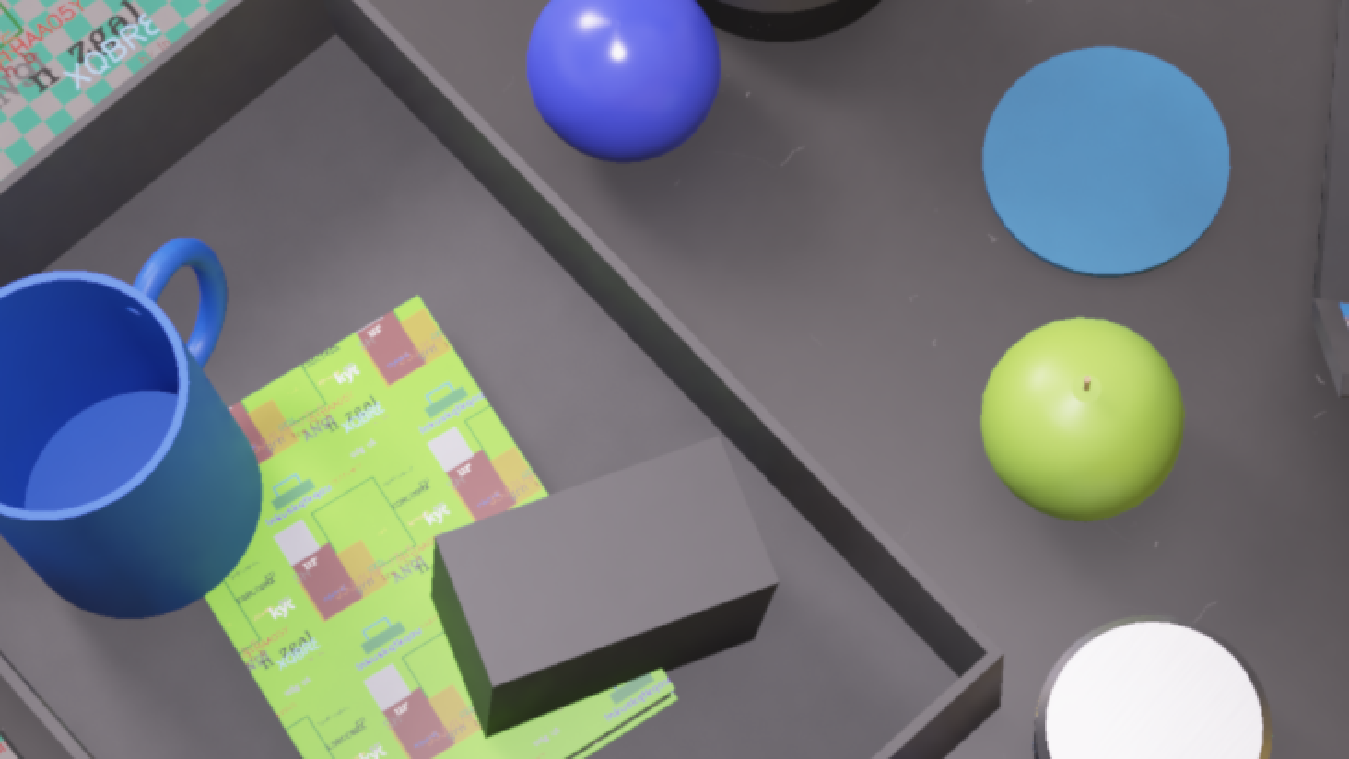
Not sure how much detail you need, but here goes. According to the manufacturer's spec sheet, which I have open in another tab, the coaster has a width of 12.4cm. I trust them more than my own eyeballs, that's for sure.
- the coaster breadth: 12.4cm
